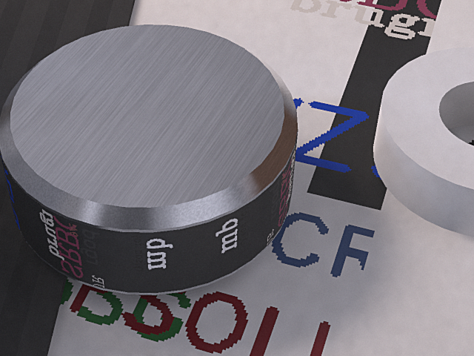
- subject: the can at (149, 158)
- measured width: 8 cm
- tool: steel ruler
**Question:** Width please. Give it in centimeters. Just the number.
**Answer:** 8

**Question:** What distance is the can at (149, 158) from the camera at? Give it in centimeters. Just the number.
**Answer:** 24.9

